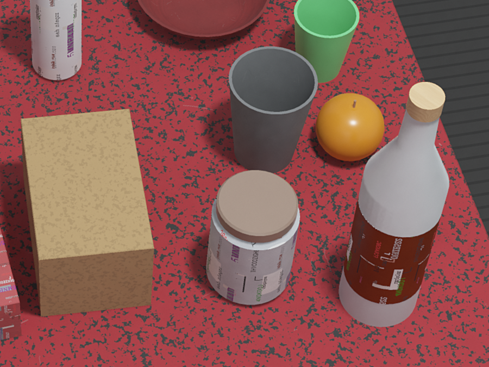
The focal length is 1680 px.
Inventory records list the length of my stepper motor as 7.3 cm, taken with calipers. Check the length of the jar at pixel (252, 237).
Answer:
13 cm.
